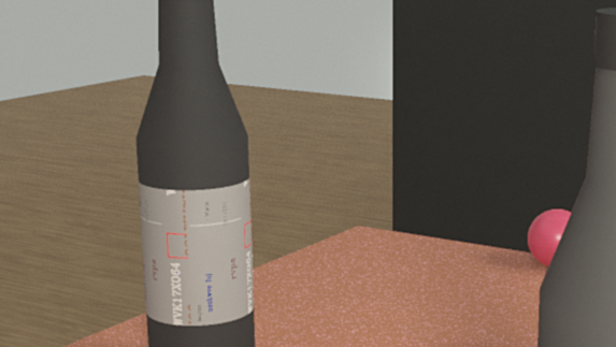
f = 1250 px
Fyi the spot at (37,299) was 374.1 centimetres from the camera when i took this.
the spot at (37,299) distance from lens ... 374.1 centimetres
